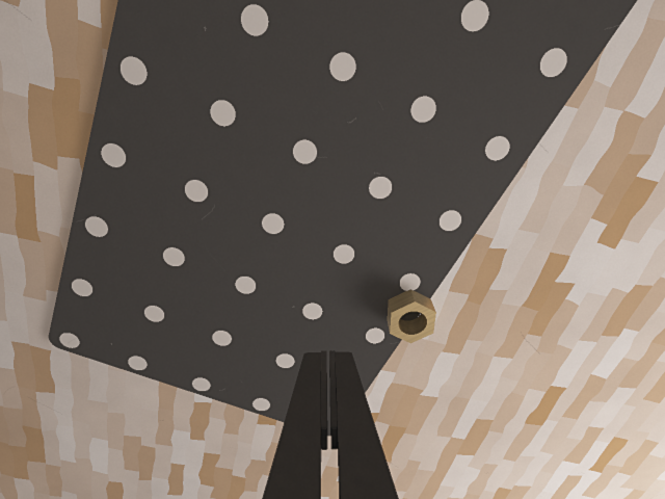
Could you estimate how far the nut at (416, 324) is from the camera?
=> 243 millimetres
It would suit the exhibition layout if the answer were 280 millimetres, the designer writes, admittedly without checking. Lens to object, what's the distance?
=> 243 millimetres
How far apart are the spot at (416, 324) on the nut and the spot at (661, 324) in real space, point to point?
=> 156 millimetres
